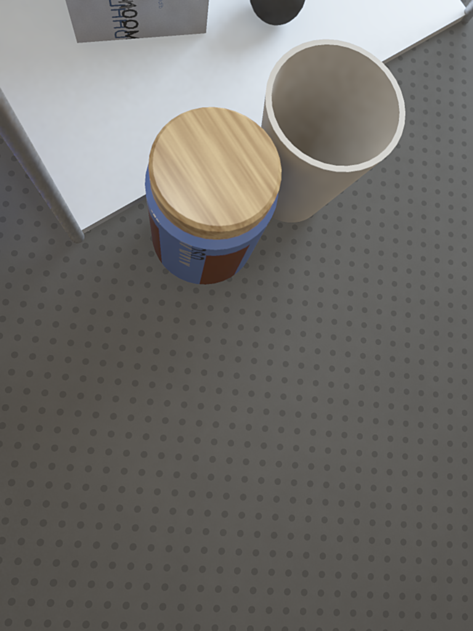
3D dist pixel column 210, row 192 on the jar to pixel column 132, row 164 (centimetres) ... 11.8
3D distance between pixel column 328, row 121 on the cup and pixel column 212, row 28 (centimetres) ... 12
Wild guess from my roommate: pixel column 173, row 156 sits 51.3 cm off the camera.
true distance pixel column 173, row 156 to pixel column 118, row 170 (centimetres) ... 10.6
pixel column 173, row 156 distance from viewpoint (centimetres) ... 20.5
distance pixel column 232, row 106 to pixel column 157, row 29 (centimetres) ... 7.1
